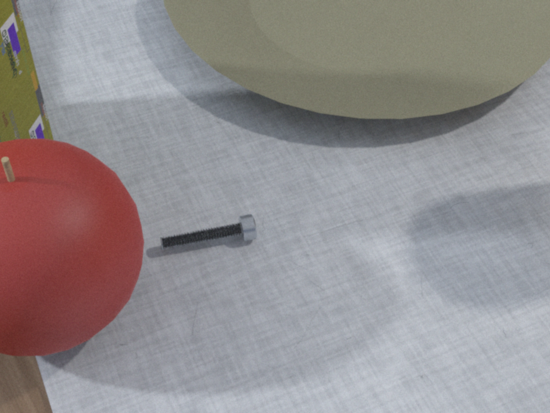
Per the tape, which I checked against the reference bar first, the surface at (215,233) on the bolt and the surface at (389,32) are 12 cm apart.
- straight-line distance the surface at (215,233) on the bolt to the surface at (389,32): 12 cm
